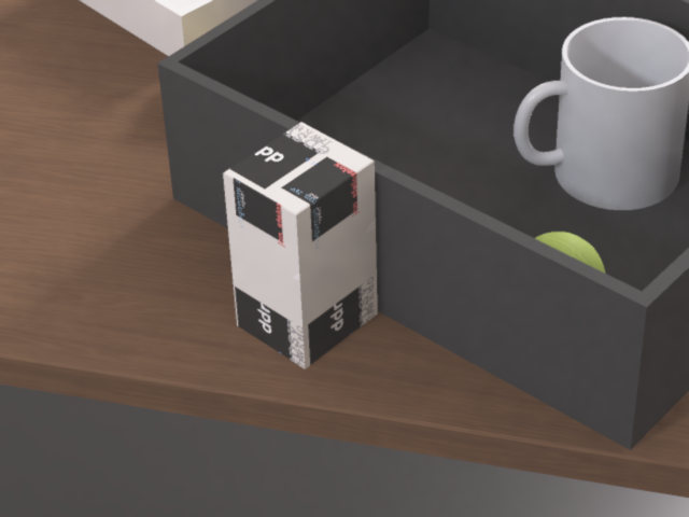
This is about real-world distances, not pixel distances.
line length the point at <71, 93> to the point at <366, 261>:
37 cm.
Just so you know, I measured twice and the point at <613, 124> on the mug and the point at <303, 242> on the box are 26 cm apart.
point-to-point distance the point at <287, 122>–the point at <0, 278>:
24 cm.
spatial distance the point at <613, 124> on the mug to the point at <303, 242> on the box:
26 cm.
